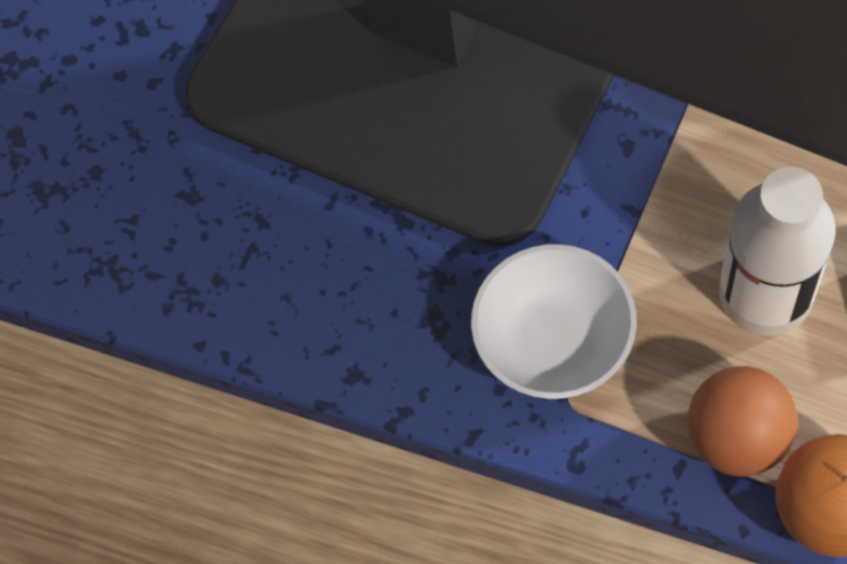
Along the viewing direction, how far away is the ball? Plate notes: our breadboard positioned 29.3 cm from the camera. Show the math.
Real size ~ 5.5 cm
Opposite edges: (688, 421), (797, 421)
Apparent size = 797 - 688 = 109 px
Focal length ~ 1740 px
Depth = focal length * real size / apparent size = 1740 * 5.5 / 109 = 87.8 cm
